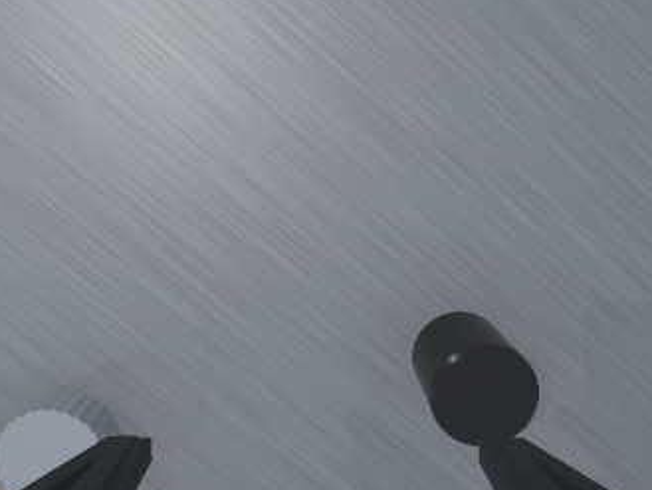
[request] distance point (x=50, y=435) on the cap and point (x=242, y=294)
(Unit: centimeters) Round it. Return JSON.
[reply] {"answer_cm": 8}
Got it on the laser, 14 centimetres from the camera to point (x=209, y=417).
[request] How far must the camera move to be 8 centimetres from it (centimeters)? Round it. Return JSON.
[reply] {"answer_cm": 6}
